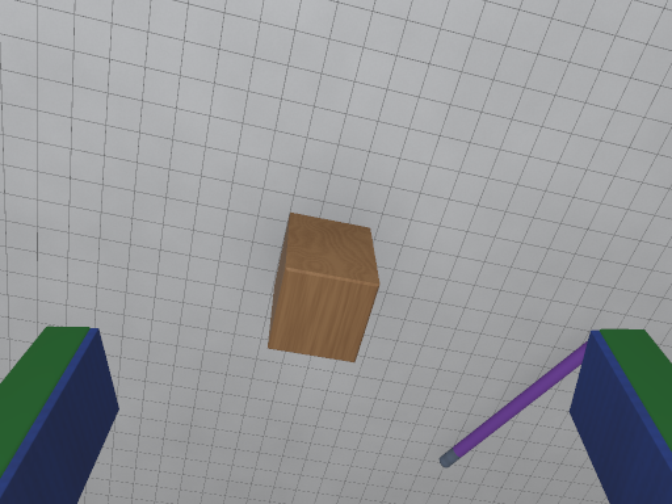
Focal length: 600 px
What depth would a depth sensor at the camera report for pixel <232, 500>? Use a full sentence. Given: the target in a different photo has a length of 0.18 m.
The depth of pixel <232, 500> is 0.374 m.
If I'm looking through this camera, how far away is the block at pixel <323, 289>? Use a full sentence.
The distance from the camera to the block at pixel <323, 289> is 0.237 m.
